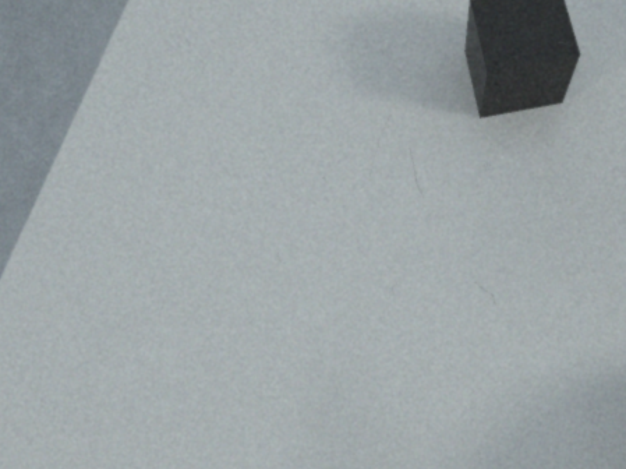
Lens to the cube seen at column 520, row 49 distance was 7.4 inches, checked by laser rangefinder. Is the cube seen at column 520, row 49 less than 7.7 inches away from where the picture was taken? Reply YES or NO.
YES

